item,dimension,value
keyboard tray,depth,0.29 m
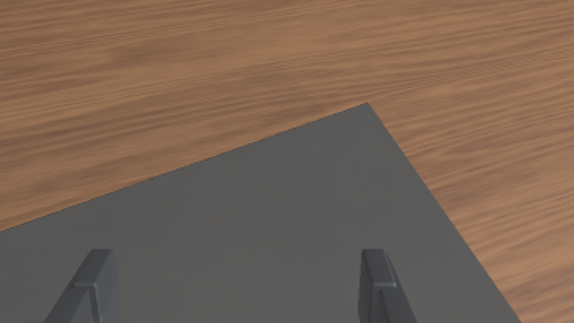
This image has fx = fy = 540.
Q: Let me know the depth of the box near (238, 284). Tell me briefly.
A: The camera is 0.265 m from the box near (238, 284).
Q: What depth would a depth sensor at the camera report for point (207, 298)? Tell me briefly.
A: The camera is 0.259 m from point (207, 298).
